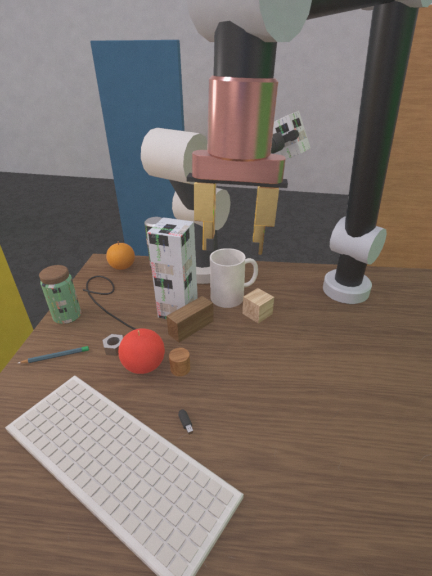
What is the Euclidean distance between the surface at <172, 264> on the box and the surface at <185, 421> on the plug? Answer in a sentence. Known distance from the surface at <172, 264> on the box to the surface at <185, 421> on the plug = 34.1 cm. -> The straight-line distance between the surface at <172, 264> on the box and the surface at <185, 421> on the plug is 34.1 cm.
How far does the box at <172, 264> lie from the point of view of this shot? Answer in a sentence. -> Seen from the camera, the box at <172, 264> lies at a depth of 82.7 cm.
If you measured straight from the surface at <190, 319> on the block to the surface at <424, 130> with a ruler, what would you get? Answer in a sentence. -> As the crow flies, the surface at <190, 319> on the block to the surface at <424, 130> is 134.9 cm.
